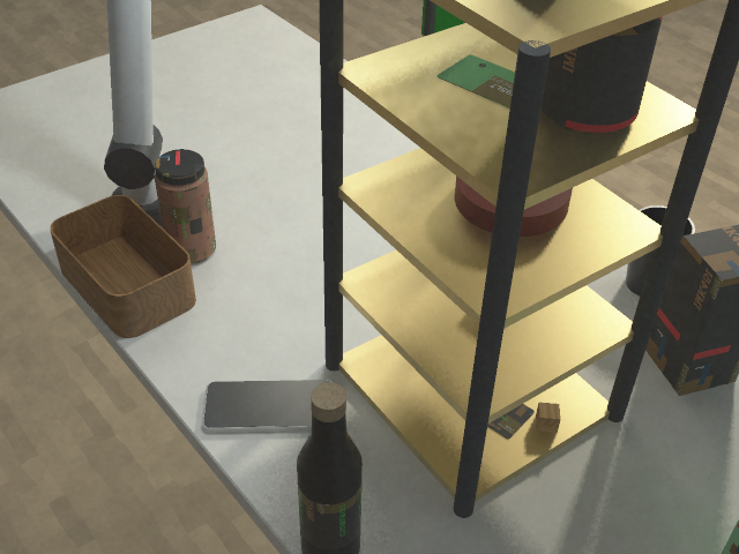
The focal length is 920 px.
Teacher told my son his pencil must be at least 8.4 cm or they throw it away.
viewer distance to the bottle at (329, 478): 82 cm
